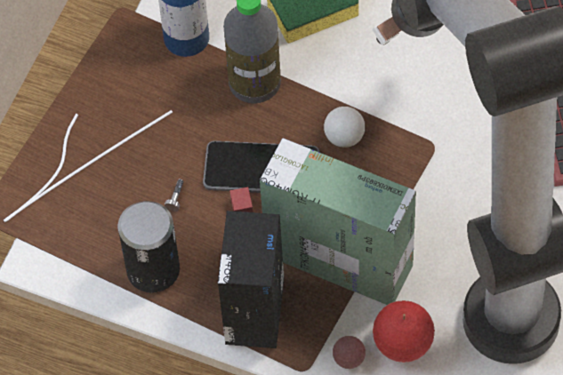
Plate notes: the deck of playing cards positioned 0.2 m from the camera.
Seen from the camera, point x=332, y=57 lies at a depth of 3 m.
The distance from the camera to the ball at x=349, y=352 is 2.7 m.
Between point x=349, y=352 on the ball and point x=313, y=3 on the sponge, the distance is 0.5 m.
